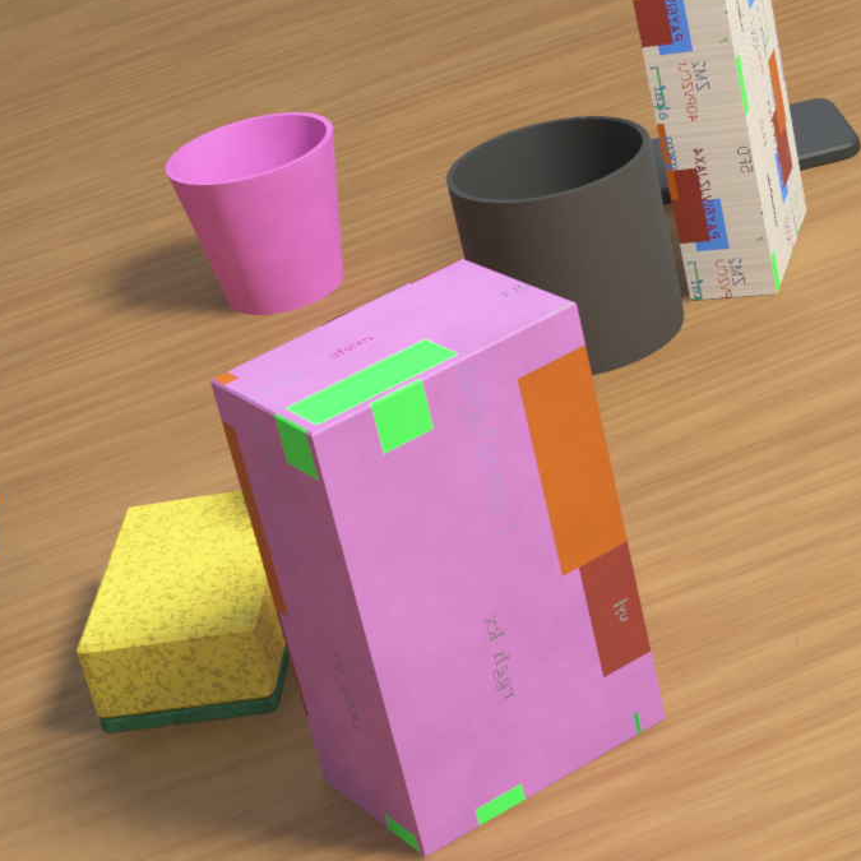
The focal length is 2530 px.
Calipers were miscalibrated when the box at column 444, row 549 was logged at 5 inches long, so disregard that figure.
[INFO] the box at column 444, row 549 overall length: 7 inches
